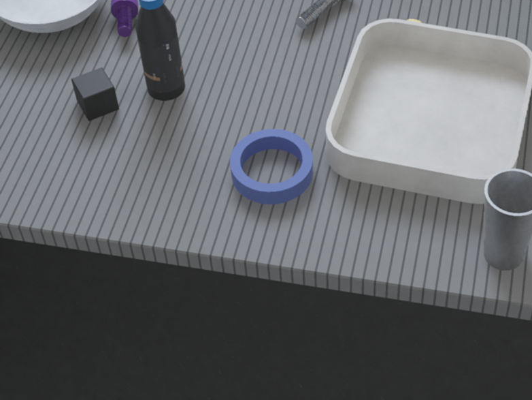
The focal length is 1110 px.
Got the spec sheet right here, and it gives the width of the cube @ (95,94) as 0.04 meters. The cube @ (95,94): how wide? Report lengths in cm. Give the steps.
True size ≈ 4.0 cm, as given
Answer: 4.0 cm
